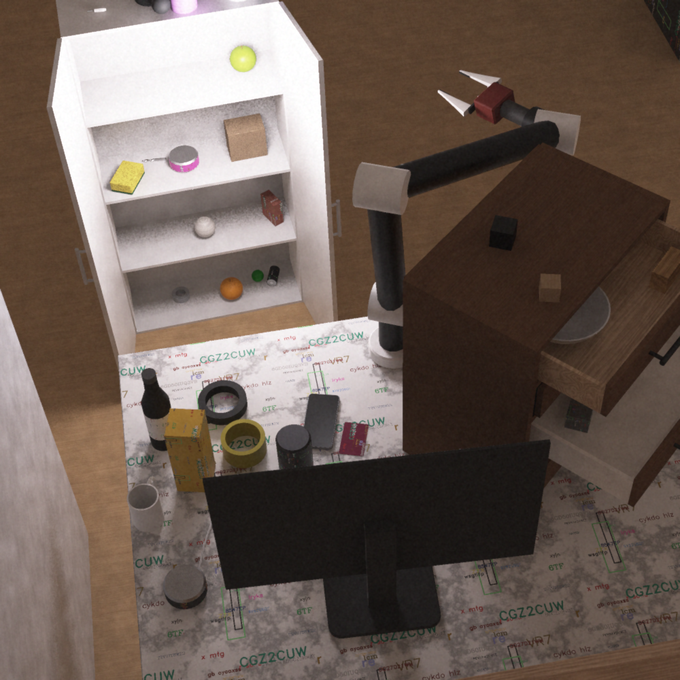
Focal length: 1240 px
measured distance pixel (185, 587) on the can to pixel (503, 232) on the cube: 93 cm
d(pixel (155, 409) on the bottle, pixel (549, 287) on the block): 88 cm
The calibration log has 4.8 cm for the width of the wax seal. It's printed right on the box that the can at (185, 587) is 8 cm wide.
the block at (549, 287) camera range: 212 cm
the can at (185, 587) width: 8 cm
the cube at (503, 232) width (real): 5 cm
